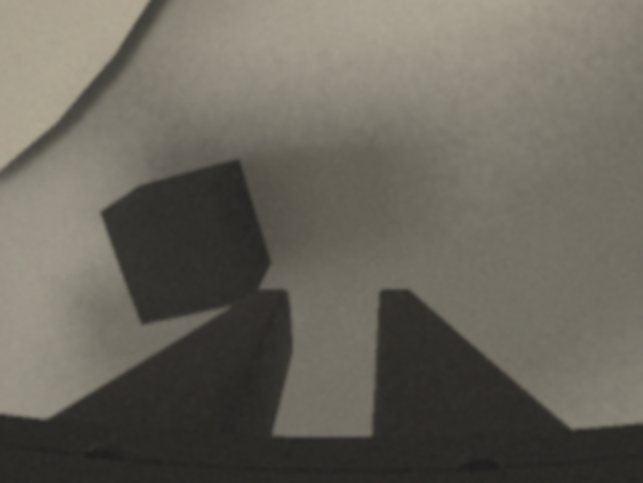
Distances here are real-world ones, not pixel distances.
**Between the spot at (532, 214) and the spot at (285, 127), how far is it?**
Approximately 64 millimeters

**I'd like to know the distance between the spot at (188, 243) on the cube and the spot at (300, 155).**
Approximately 37 millimeters

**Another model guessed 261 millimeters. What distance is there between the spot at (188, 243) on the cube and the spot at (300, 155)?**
Approximately 37 millimeters

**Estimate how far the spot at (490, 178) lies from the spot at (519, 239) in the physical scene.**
Approximately 18 millimeters

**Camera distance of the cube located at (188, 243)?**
Approximately 149 millimeters

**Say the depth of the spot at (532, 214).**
Approximately 167 millimeters

